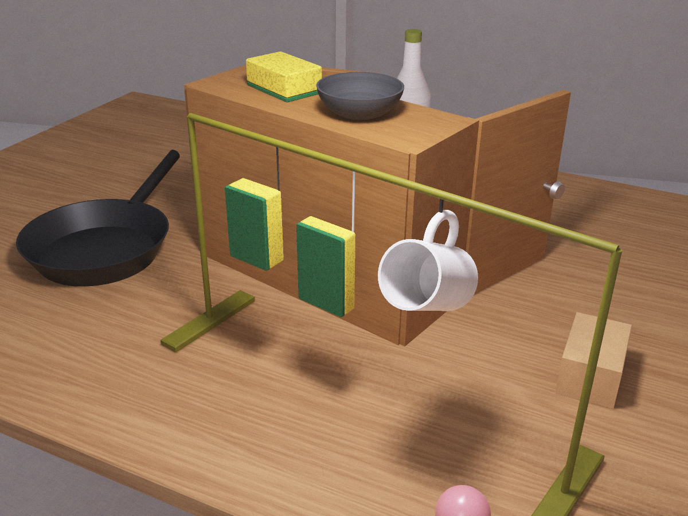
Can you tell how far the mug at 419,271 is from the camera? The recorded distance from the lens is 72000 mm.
About 873 mm, going by the photo. Is 72000 mm a typo?
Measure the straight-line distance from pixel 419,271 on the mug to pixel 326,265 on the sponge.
roughly 108 mm
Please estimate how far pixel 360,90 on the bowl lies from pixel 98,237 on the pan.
roughly 546 mm
